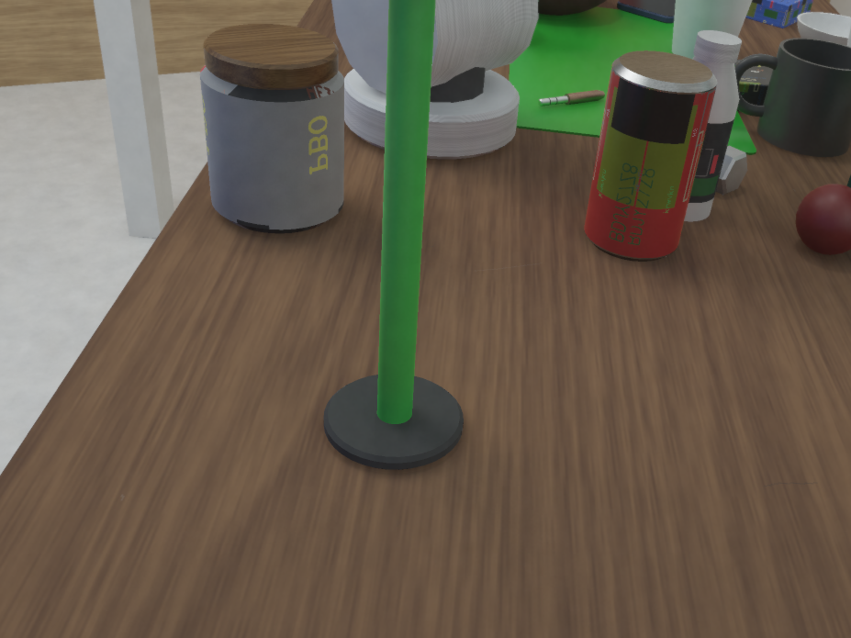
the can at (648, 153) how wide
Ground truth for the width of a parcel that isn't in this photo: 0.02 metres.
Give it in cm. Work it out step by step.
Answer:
Distance ≈ 58.5 cm
Edges: (597, 147), (697, 165)
Size in the image = √((697 − 597)² + (165 − 147)²) = 102 px
Focal length ≈ 920 px
Actual size = distance × size in the image / focal length = 58.5 × 102 / 920 = 6.5 cm
